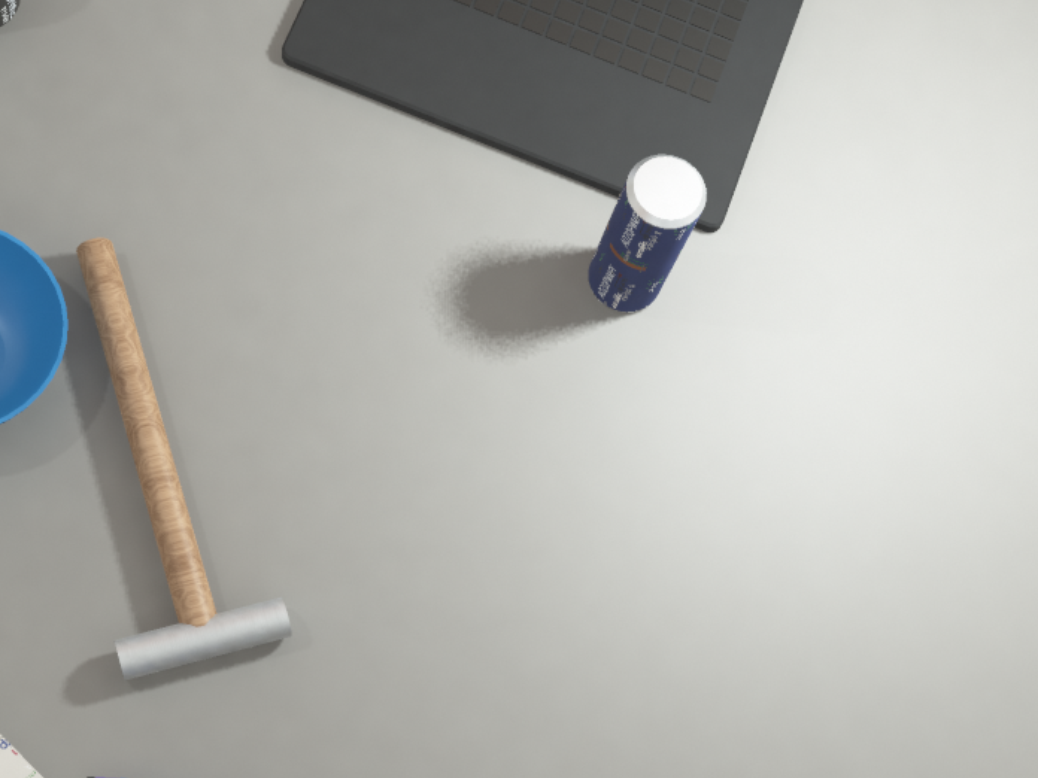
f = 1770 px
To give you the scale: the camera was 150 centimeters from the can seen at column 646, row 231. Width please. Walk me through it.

Distance from the camera = 150.0 cm (given)
Edges: (611, 218), (680, 249)
Apparent size = √((680 − 611)² + (249 − 218)²) = 76 px
True size = distance from the camera × apparent size ÷ focal length = 150.0 × 76 ÷ 1770 = 6.4 cm
